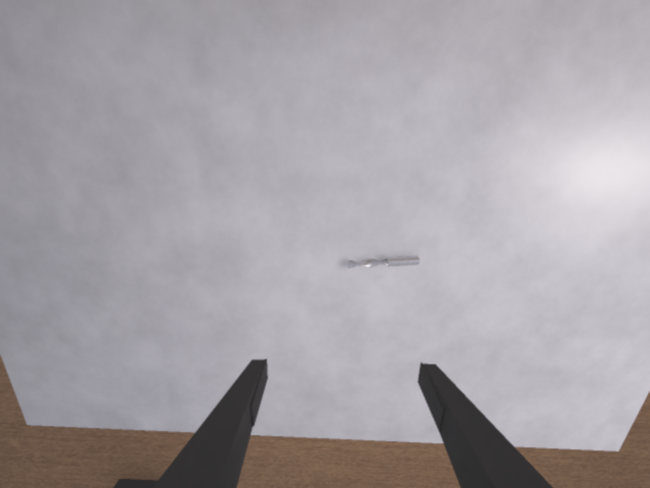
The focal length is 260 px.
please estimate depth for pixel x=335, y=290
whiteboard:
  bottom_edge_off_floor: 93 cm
31.4 cm
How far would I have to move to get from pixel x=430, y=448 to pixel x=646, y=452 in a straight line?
133.1 cm
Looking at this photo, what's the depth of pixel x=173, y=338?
33.6 cm
